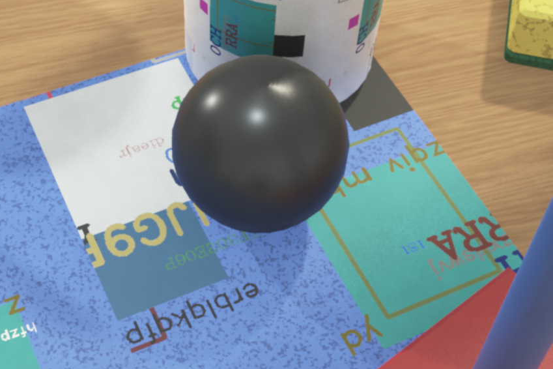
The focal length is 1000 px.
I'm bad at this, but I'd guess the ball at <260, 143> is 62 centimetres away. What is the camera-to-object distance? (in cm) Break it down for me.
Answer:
True size ≈ 6.4 cm
Opposite edges: (185, 95), (334, 191)
Apparent size = √((334 - 185)² + (191 - 95)²) = 177 px
Depth = focal length · true size / apparent size = 1000 · 6.4 / 177 = 36.2 cm
